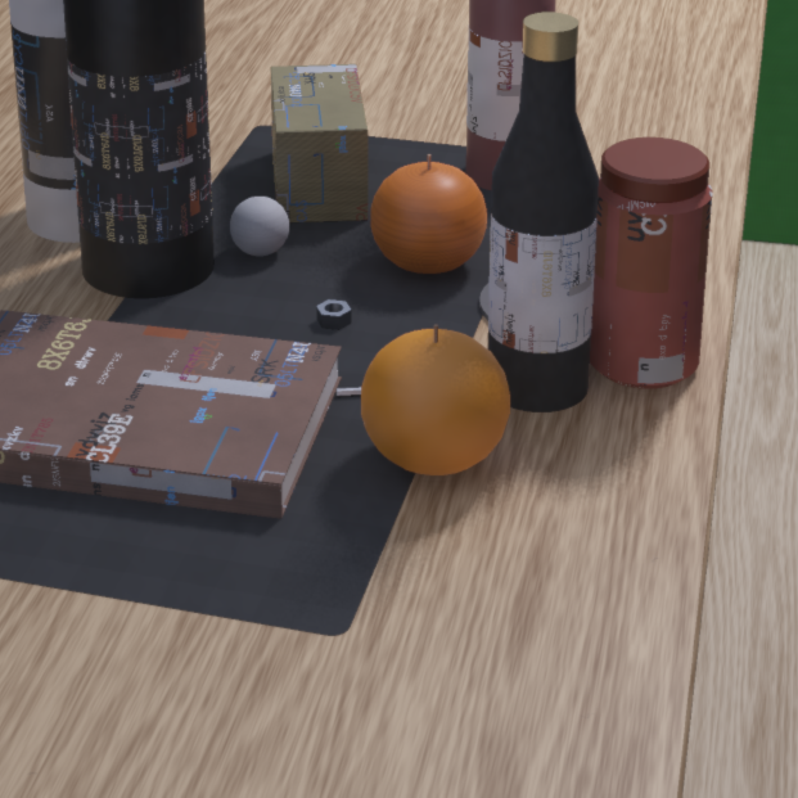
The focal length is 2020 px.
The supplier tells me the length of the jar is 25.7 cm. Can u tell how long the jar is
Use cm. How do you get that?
Physical size ~ 25.7 cm (your figure)
Answer: 25.7 cm
